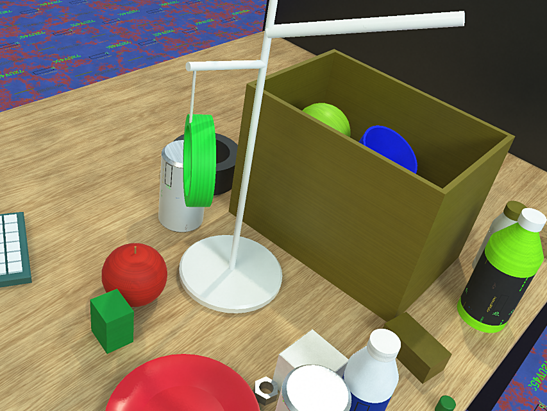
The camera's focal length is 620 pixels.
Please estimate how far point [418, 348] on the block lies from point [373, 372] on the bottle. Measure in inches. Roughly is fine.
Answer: Close to 7in.
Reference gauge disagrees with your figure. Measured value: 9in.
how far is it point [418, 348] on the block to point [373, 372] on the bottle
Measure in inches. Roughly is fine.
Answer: From what you told me, 9in.
